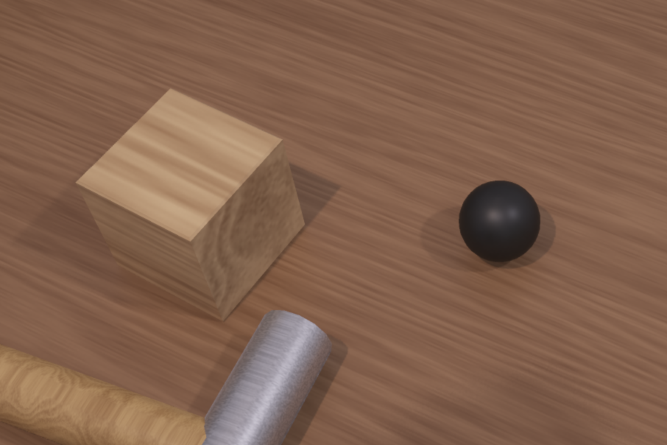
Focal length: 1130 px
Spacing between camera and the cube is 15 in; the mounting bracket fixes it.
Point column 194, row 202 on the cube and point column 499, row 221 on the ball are 4 in apart.
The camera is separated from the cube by 15 in.
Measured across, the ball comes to 1 in.
